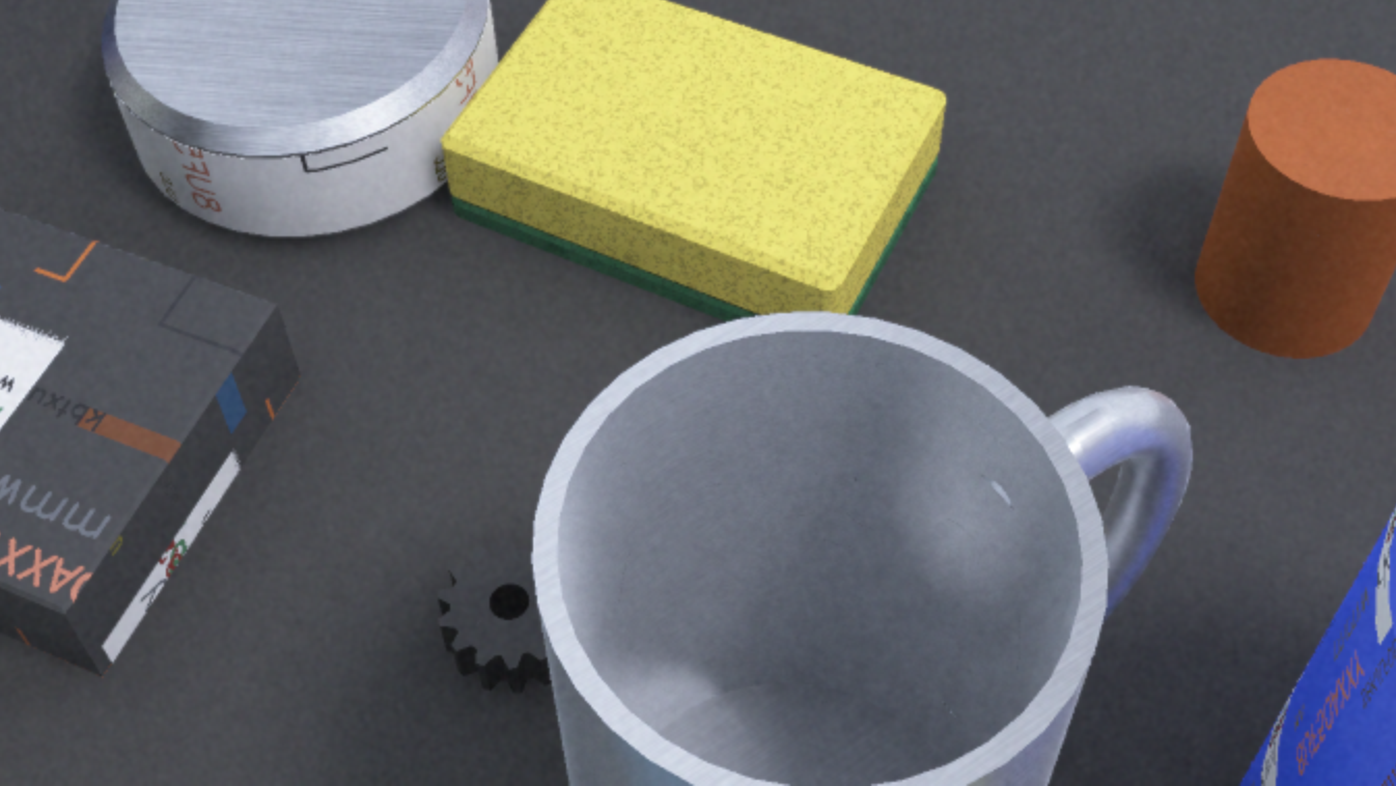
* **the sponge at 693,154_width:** 6.2 cm
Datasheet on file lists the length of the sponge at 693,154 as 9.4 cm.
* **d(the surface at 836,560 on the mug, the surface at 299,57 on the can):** 16.7 cm
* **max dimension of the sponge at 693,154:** 9.4 cm
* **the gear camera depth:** 32.6 cm
